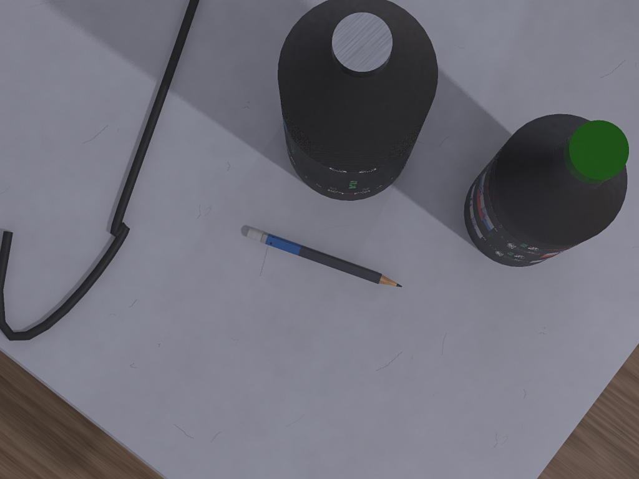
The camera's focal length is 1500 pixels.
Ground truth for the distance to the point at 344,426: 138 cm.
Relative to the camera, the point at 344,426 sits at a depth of 138 cm.
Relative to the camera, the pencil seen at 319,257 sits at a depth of 138 cm.
